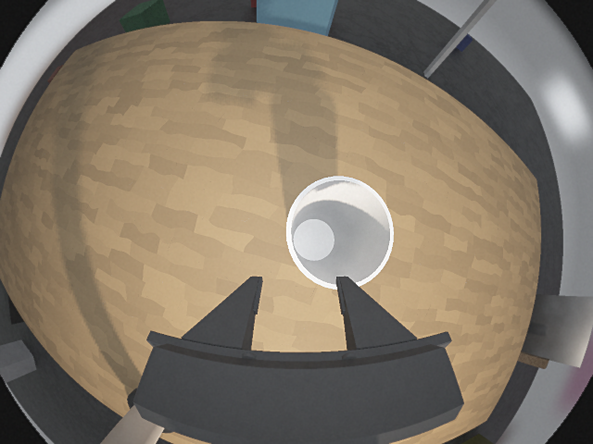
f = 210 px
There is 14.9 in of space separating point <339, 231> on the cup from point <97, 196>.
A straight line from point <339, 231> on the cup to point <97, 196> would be 14.9 in long.
